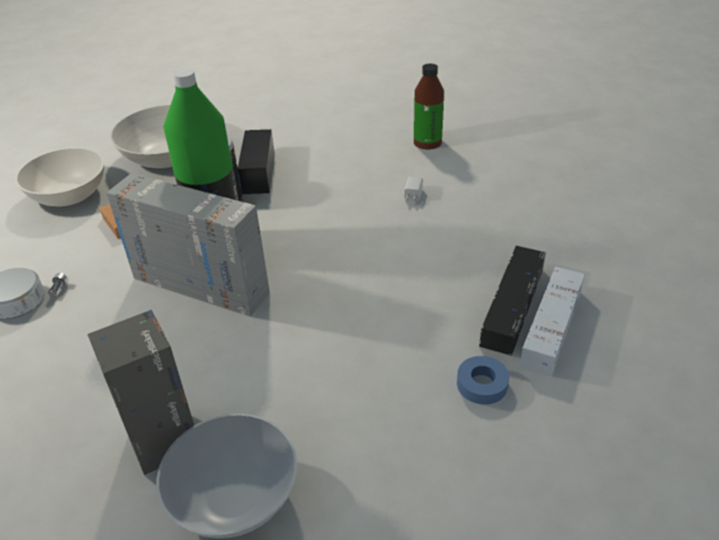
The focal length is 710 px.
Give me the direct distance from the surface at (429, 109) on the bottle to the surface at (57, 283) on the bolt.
around 720 mm
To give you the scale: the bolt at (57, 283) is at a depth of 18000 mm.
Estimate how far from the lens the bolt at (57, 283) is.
About 1100 mm, going by the photo. Is 18000 mm a typo?
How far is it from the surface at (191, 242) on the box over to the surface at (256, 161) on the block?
around 319 mm
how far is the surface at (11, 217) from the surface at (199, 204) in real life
around 487 mm
